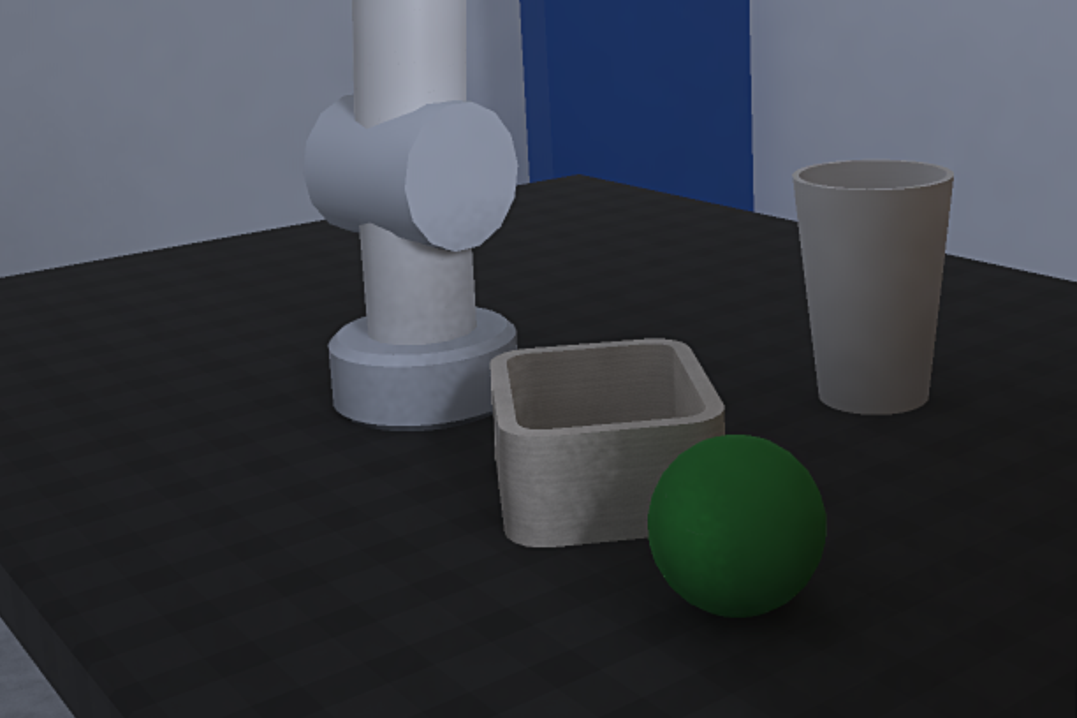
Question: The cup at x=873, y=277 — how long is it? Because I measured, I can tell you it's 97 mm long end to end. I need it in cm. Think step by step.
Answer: True size ~ 9.7 cm, as given
There's nothing to calculate: the length is 9.7 cm.
